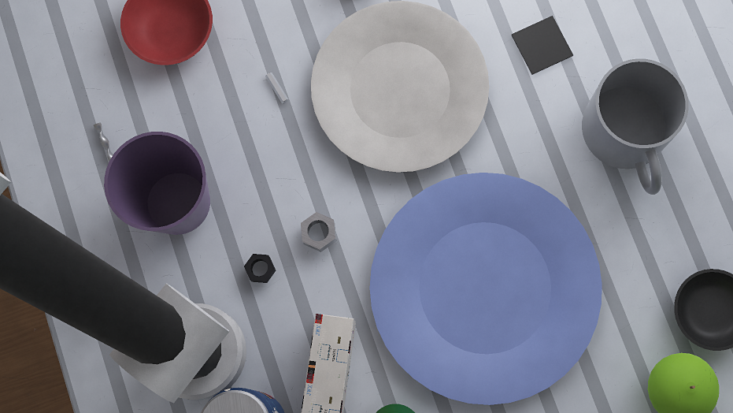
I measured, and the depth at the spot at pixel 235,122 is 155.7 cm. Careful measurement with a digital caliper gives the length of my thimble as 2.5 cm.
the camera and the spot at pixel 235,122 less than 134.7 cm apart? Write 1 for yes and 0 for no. 0
